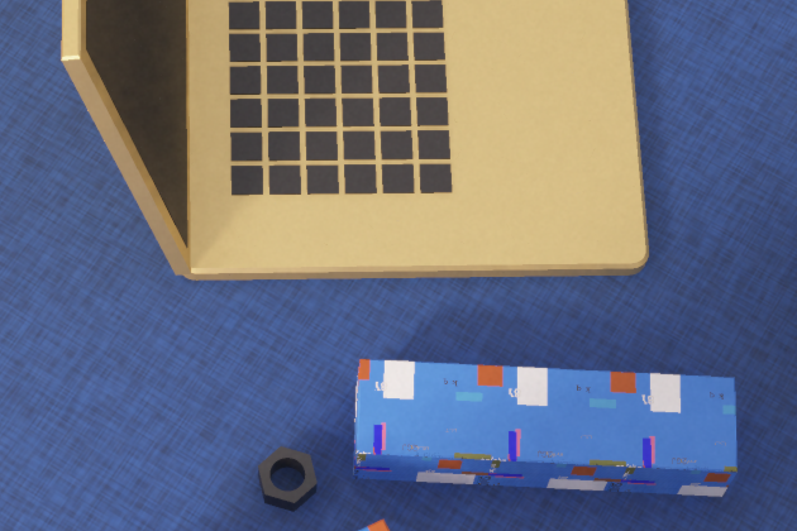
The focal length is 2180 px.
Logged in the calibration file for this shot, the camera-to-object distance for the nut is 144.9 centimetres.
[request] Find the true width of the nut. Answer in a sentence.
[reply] Width-wise, the nut comes in at 3.6 centimetres.
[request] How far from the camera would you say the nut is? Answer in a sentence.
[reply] The camera is separated from the nut by 144.9 centimetres.
